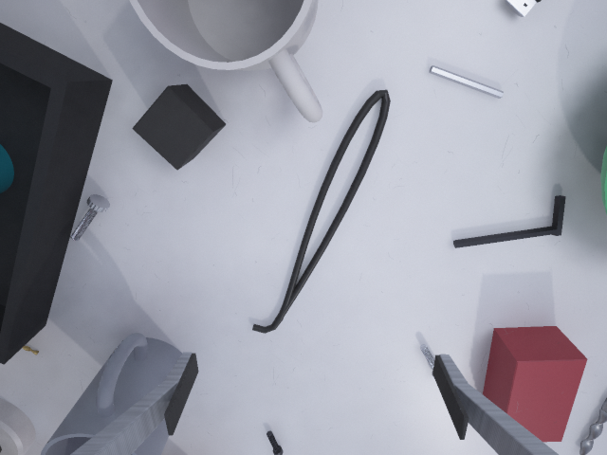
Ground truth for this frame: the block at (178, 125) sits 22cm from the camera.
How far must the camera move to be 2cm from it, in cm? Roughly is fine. 20cm
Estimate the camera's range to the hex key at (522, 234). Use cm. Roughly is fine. approximately 27cm
